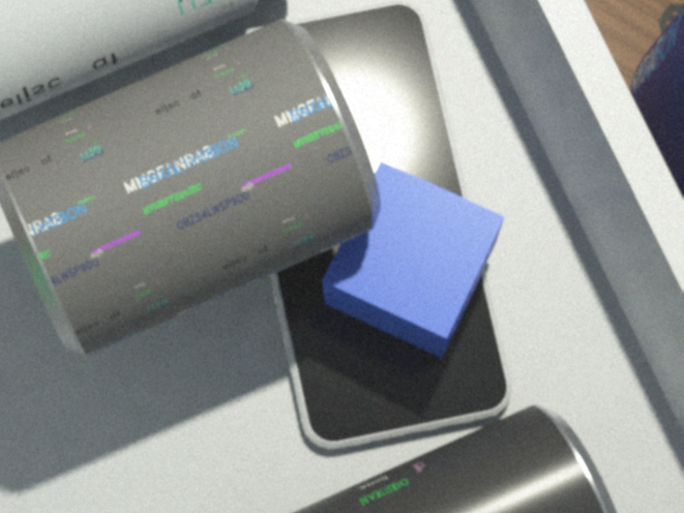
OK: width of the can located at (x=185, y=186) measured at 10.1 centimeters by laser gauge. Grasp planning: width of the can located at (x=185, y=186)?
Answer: From what you told me, 10.1 centimeters.
